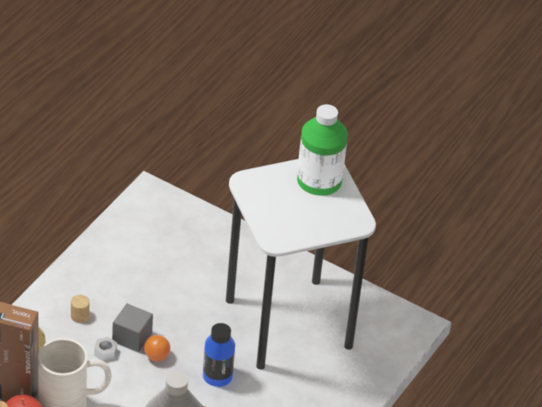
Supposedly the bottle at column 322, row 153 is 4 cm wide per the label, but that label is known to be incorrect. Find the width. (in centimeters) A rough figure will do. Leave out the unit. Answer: 7
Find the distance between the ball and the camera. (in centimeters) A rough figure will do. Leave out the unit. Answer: 351
